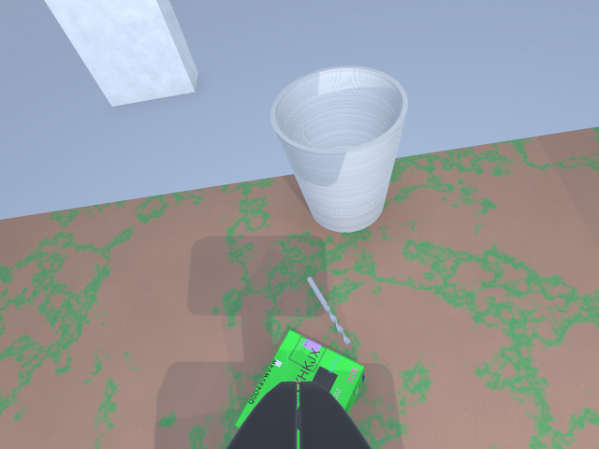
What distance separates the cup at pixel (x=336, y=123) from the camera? 31.3 cm.
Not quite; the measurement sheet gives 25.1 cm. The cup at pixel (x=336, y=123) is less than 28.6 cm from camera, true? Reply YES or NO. YES.
